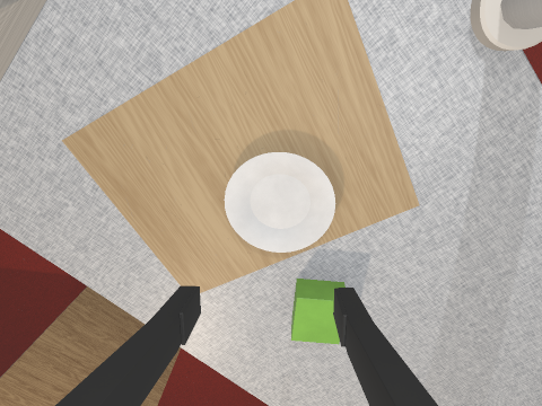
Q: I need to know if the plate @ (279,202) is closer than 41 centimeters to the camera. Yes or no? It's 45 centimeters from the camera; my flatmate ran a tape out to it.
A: no
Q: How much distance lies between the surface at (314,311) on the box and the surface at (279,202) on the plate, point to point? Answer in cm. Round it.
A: 19 centimeters
